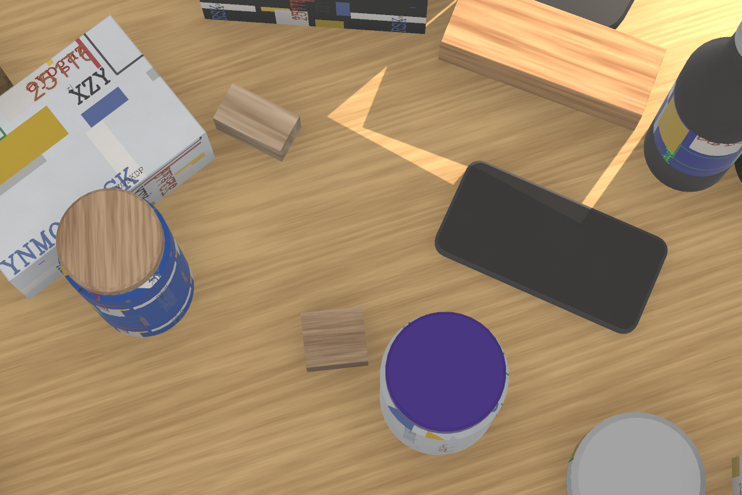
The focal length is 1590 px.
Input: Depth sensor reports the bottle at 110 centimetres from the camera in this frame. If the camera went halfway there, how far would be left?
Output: 55 centimetres
